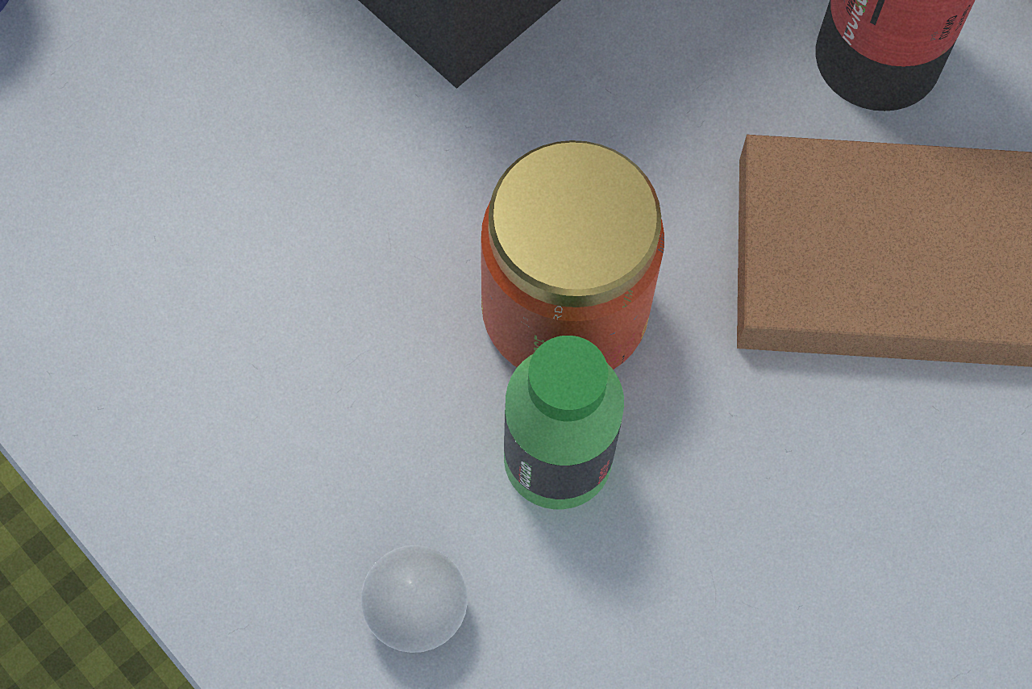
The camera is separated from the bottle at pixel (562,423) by 66.2 centimeters.
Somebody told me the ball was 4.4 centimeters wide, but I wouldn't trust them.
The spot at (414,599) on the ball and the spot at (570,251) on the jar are 14.9 centimeters apart.
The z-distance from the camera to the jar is 67.9 centimeters.
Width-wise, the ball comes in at 4.2 centimeters.
